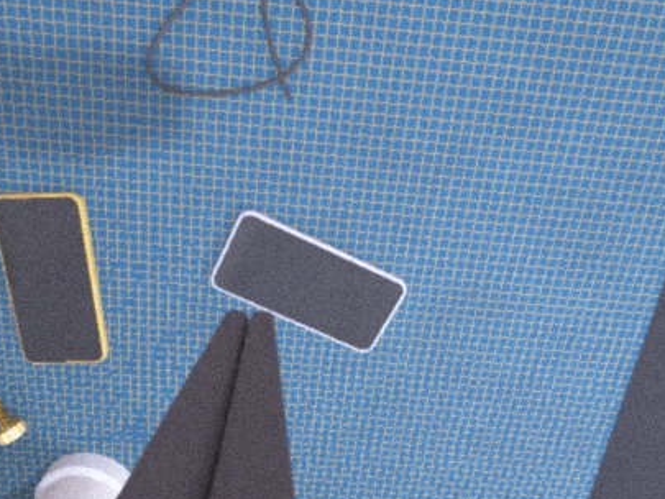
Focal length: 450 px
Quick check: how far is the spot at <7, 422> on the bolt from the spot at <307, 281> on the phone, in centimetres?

Roughly 29.5 cm

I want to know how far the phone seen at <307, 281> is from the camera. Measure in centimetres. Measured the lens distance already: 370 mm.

37 cm

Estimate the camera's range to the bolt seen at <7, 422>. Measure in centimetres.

Roughly 38.1 cm

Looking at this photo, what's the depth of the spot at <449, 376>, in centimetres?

Roughly 42.1 cm

